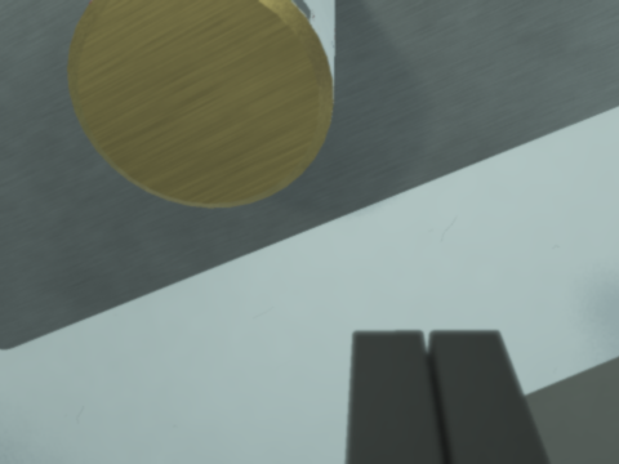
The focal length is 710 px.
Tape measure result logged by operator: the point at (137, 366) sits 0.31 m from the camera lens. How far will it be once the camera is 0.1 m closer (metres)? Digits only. 0.21
